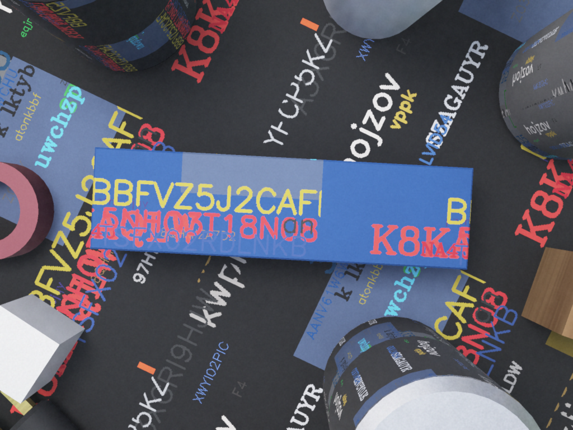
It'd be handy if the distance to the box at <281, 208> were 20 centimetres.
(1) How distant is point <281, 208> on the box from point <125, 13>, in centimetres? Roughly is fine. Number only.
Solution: 11
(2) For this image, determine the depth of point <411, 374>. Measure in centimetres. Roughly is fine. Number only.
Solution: 20
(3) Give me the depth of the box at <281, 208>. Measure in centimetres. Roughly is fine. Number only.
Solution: 26
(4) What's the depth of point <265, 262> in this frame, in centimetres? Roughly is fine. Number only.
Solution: 30
